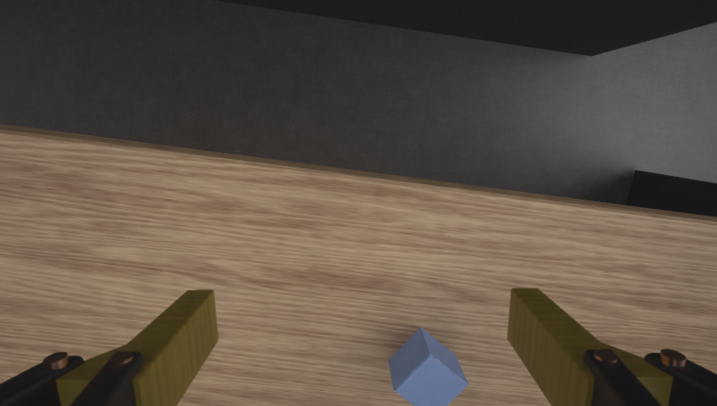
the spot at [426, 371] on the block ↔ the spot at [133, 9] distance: 950 mm
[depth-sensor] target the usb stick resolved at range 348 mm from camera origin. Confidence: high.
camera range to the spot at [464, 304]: 255 mm
